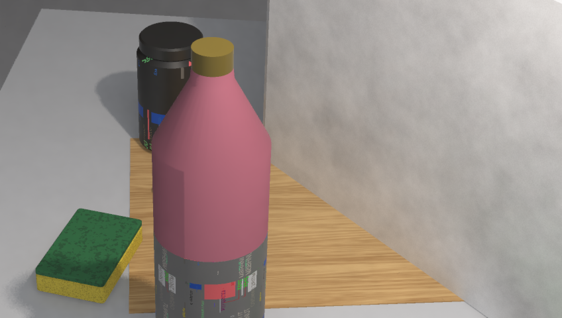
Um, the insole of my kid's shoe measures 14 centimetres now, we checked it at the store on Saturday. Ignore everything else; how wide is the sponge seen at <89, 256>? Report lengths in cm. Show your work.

Depth ≈ 109.1 cm
Edges: (58, 236), (121, 274)
Size in the image = sqrt((121 - 58)^2 + (274 - 236)^2) = 74 px
Focal length ≈ 1180 px
Actual size = depth * size in the image / focal length = 109.1 * 74 / 1180 = 6.8 cm
